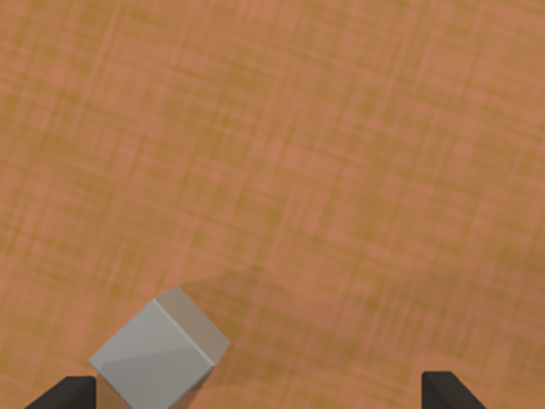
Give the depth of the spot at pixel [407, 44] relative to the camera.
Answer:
0.17 meters.
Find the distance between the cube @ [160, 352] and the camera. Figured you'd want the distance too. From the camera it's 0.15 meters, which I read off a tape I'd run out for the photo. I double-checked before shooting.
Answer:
0.15 meters.
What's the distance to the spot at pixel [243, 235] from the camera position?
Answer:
0.18 meters.
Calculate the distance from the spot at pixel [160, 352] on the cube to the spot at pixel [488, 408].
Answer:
0.12 meters.
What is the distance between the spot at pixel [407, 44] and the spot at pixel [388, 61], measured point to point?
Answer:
0.01 meters.
